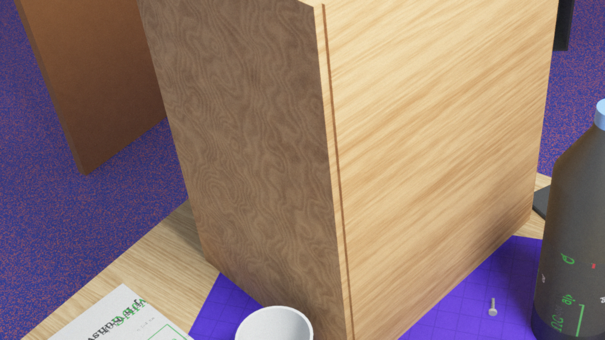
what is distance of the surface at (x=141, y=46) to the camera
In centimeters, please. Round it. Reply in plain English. Looks like 229 centimetres.
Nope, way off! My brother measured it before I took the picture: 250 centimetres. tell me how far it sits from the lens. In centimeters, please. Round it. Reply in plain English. From what you told me, 250 centimetres.
